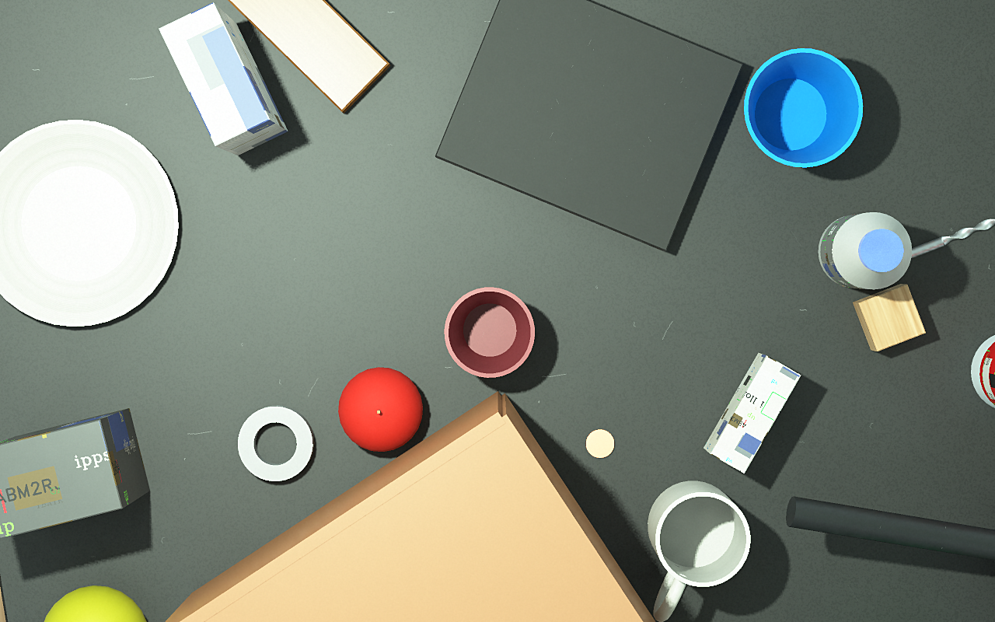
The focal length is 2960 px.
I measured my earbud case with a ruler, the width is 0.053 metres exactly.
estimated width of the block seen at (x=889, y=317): 0.04 metres
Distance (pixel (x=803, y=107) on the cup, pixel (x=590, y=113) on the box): 0.16 metres
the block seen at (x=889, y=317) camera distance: 2.17 metres
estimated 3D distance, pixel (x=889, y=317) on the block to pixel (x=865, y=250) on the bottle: 0.13 metres
